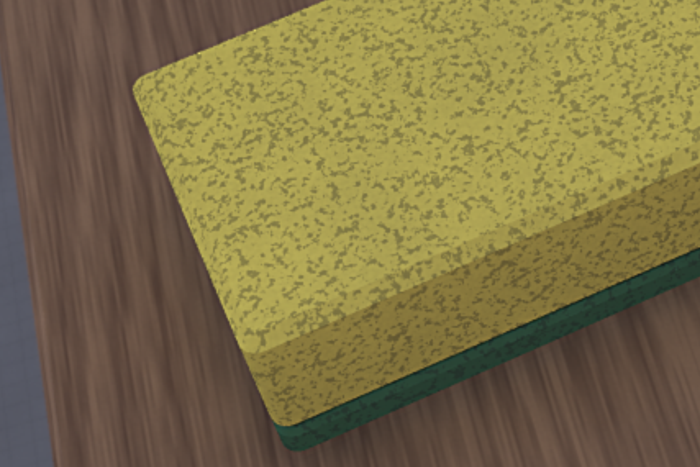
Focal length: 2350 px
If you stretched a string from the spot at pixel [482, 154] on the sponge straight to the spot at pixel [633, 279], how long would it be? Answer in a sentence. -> Going straight from the spot at pixel [482, 154] on the sponge to the spot at pixel [633, 279] covers 0.03 m.
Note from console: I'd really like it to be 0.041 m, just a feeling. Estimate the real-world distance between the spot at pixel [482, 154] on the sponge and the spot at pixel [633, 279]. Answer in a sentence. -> Measured point to point, the spot at pixel [482, 154] on the sponge and the spot at pixel [633, 279] are 0.03 m apart.
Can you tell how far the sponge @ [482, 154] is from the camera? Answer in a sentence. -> The distance between the lens and the sponge @ [482, 154] is 0.33 m.
